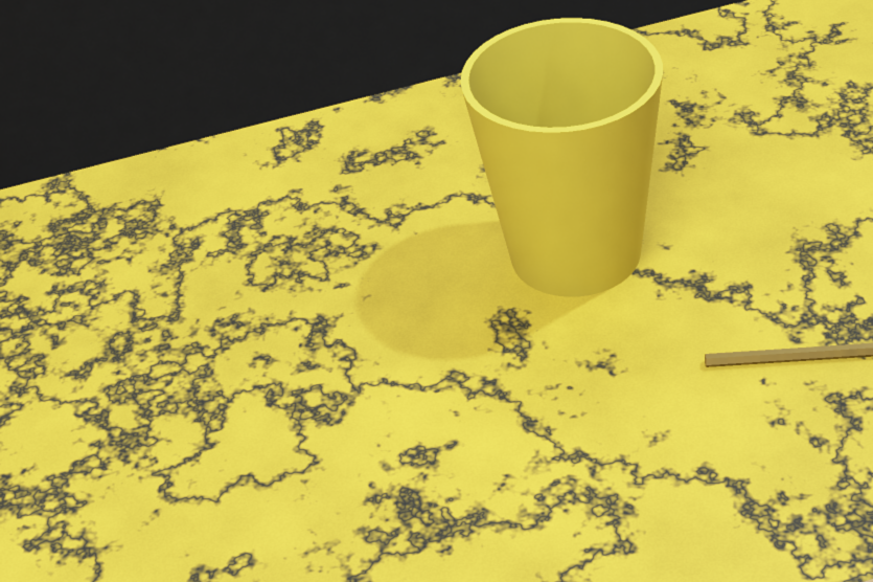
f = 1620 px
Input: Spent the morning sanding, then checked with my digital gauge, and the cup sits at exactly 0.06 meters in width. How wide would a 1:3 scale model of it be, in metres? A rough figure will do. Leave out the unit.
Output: 0.02
